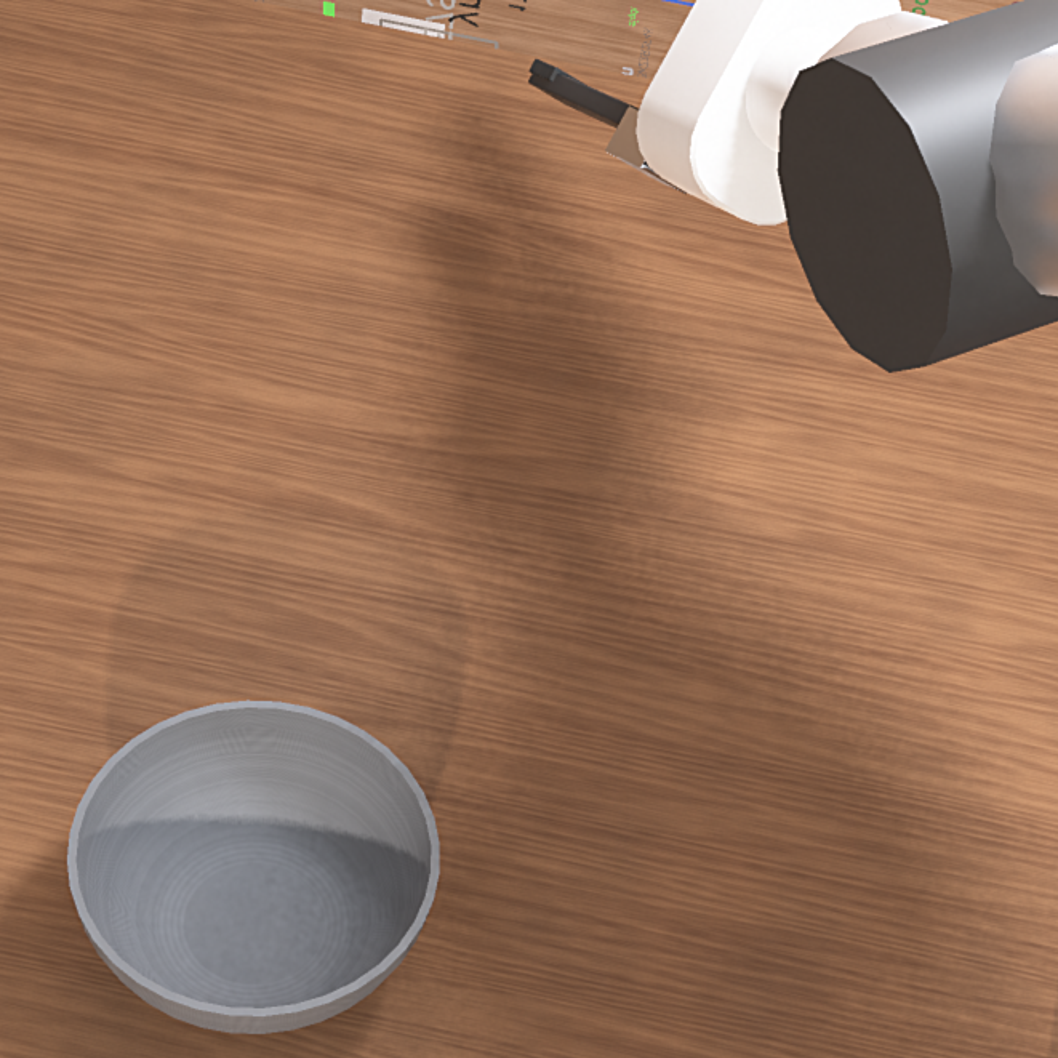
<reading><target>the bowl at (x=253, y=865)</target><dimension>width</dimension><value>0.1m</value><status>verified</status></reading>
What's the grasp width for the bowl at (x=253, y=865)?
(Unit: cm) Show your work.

True size = 10.0 cm (from the question)
There's nothing to calculate: the width is 10.0 cm.
